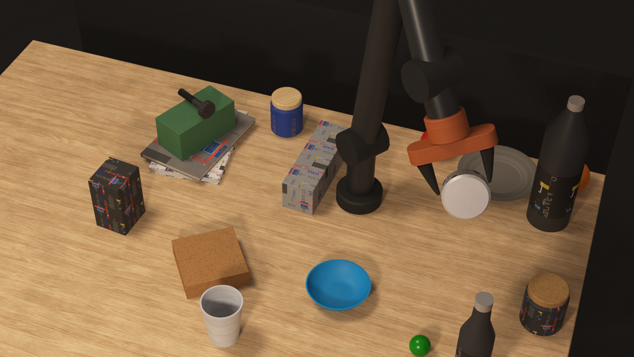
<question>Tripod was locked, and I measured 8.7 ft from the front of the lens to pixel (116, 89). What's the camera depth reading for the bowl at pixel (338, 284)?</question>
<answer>roughly 7.2 ft</answer>
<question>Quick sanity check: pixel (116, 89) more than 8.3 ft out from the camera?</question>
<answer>yes</answer>
